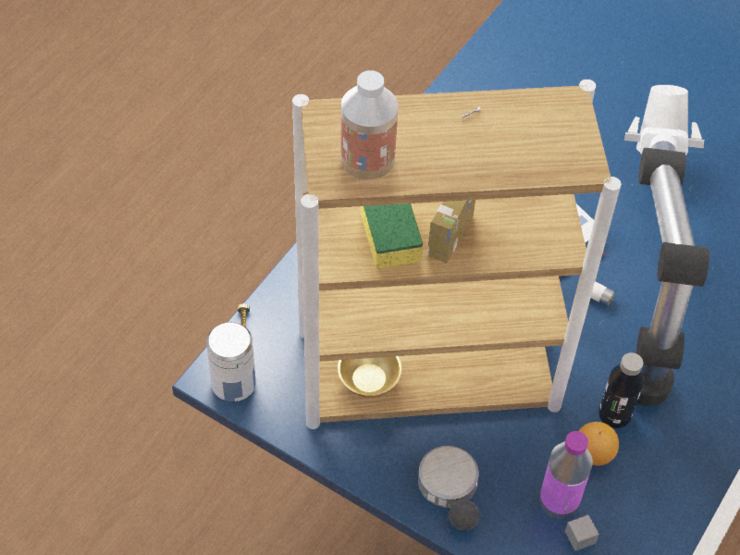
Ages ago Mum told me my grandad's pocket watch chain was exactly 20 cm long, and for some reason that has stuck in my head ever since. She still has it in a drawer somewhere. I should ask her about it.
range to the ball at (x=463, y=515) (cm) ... 194
